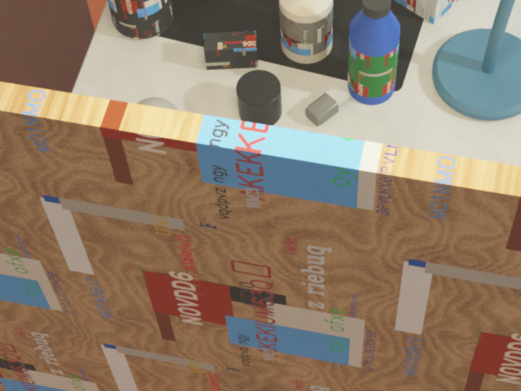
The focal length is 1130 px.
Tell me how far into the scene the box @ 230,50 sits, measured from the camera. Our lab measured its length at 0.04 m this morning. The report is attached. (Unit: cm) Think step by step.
Actual size: about 4.0 cm (as stated)
Endpoints: (204, 51), (256, 49)
Apparent size = sqrt((256 - 204)^2 + (51 - 49)^2) = 52 px
Distance = focal length * actual size / apparent size = 1130 * 4.0 / 52 = 86.9 cm
